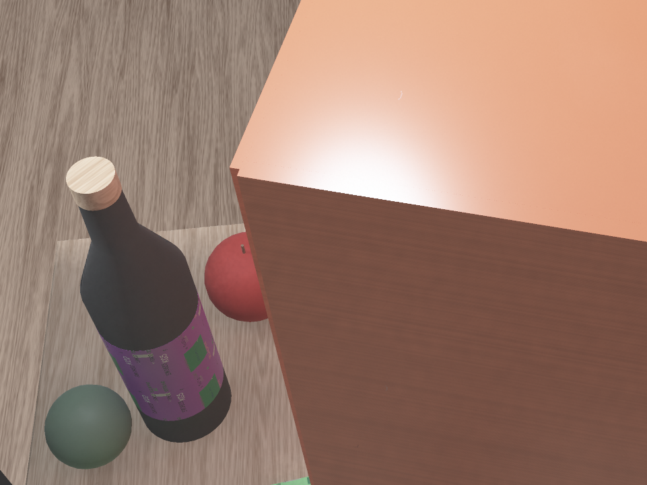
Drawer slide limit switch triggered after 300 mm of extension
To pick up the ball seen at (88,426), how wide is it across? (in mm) roughly 65 mm
